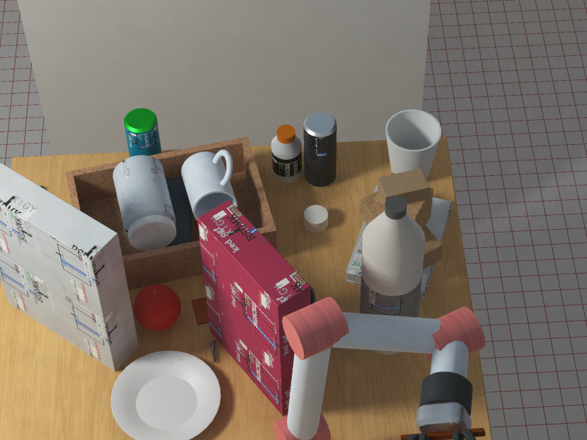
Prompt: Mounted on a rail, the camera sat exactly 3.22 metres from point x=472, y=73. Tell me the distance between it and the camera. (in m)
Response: 3.22

